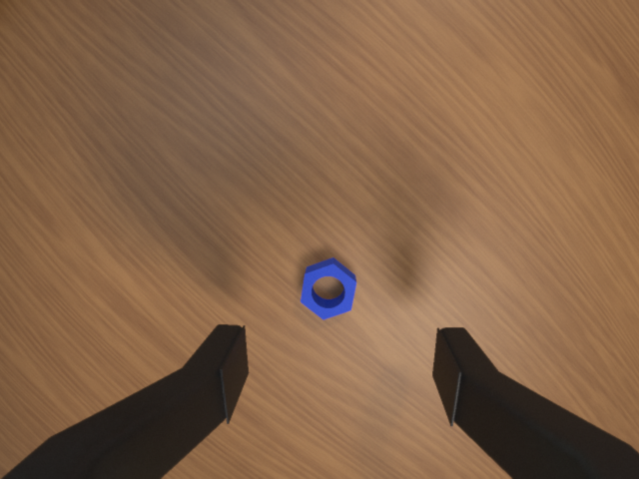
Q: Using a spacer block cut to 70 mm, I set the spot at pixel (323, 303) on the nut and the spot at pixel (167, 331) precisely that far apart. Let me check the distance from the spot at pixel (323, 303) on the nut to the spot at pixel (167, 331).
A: 70 mm
